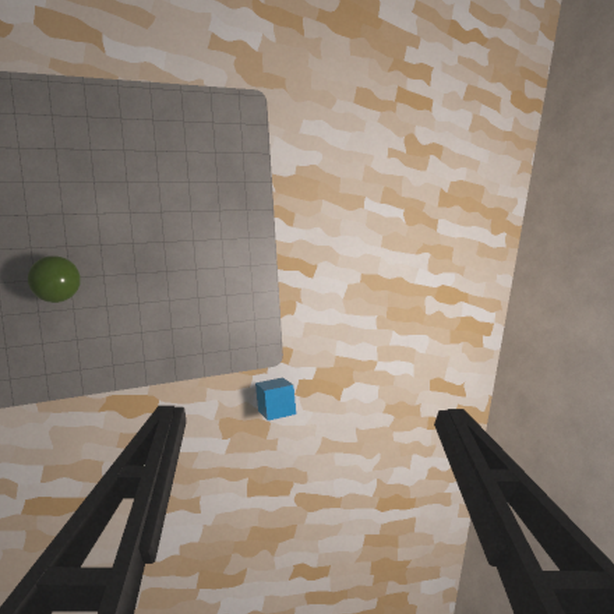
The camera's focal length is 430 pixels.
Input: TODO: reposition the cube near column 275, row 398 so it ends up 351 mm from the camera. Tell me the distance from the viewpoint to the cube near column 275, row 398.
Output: Looks like 428 mm.
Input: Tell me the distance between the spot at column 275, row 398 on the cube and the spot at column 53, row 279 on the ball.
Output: Just about 228 mm.
